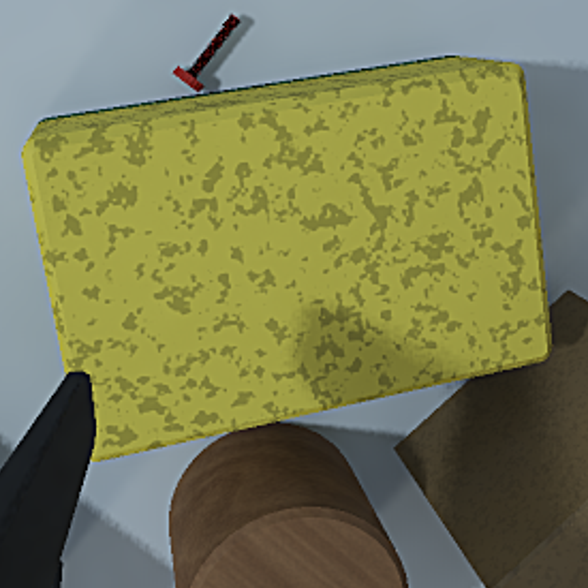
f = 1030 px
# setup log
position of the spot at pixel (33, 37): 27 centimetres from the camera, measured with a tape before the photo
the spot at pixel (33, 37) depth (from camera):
27 centimetres
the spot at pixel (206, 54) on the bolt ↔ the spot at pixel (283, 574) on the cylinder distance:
13 centimetres
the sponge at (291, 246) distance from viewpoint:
25 centimetres
